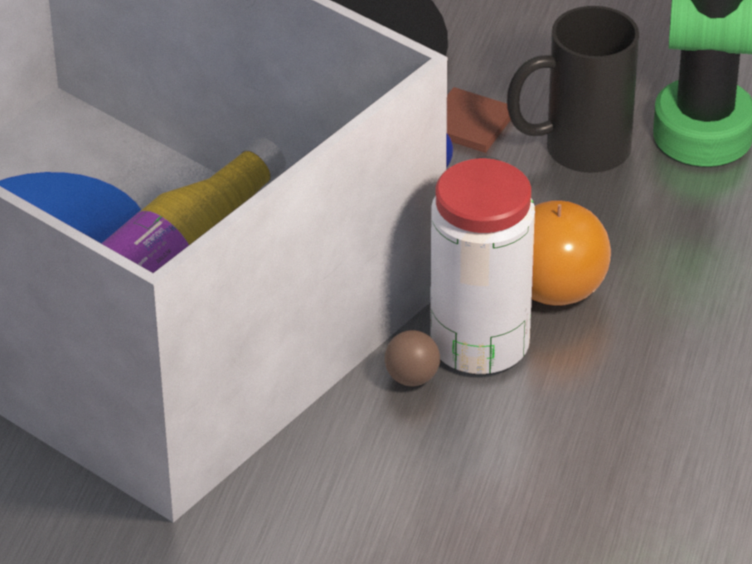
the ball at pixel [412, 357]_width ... 4cm
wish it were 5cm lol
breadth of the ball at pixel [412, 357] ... 4cm
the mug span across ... 10cm
